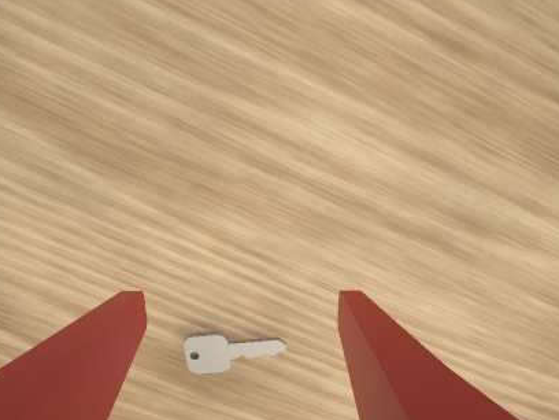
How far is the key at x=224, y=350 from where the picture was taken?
about 0.159 metres

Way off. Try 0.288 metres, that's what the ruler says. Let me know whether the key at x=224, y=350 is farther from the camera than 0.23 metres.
yes

